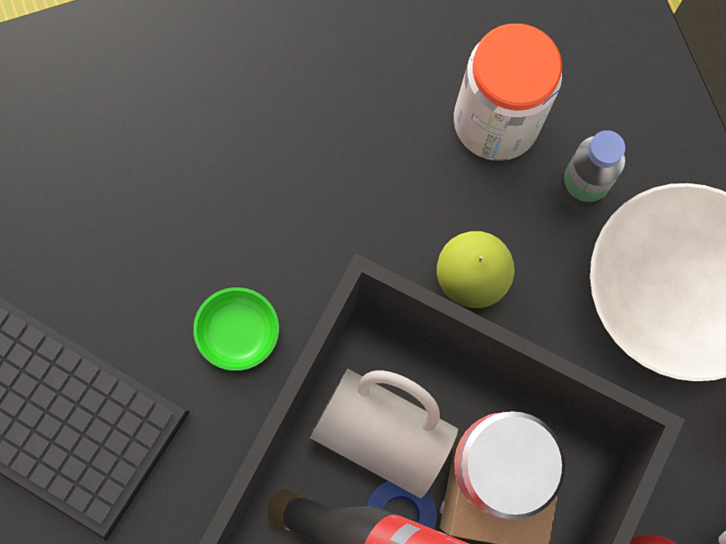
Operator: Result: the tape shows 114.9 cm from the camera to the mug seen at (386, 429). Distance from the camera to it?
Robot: 114.9 cm.
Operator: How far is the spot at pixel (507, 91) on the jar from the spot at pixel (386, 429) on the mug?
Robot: 30.2 cm.
